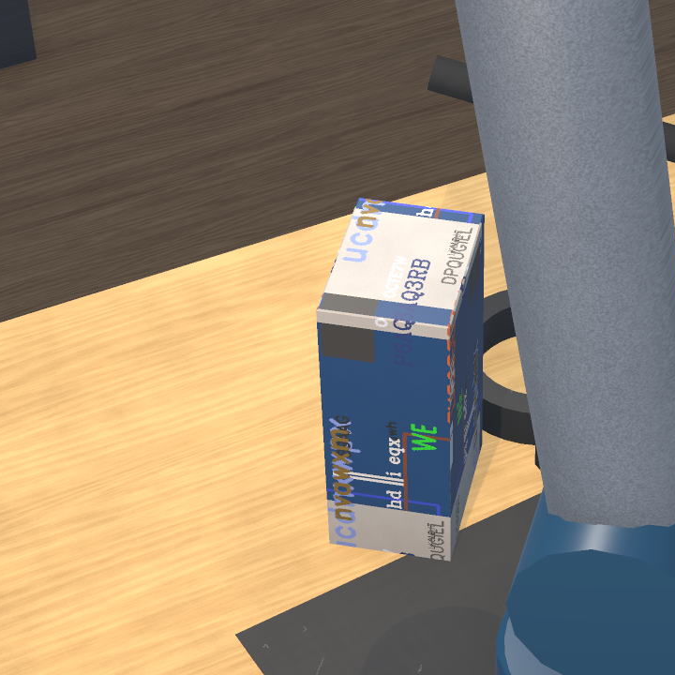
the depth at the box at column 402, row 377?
41.5 inches.

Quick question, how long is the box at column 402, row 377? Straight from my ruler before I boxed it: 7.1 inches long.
7.1 inches.

